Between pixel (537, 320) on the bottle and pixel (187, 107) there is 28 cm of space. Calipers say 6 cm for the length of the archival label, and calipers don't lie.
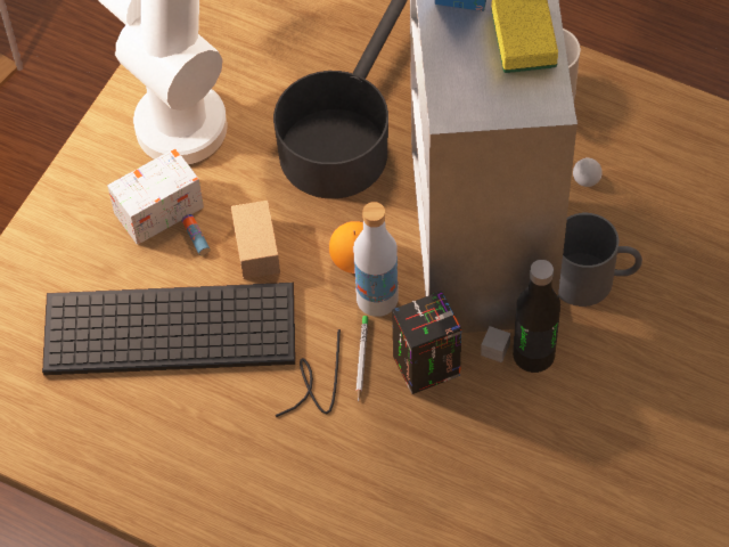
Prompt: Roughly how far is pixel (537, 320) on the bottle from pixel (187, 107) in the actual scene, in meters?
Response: 0.28 meters.

